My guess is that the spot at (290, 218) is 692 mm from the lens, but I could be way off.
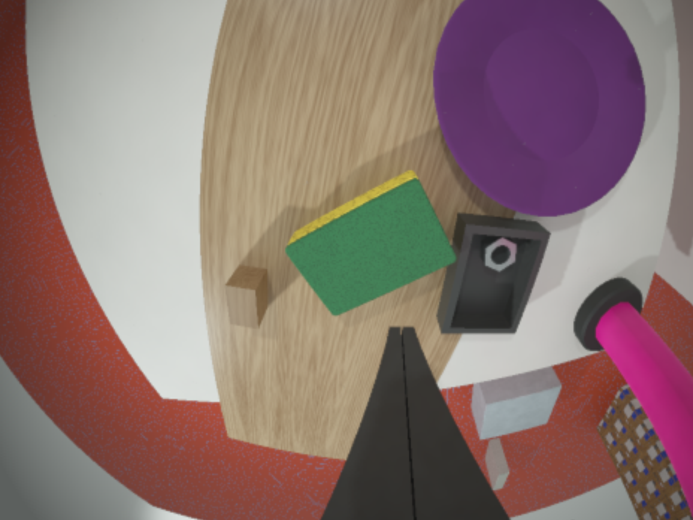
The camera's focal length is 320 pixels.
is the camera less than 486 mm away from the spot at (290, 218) Yes.
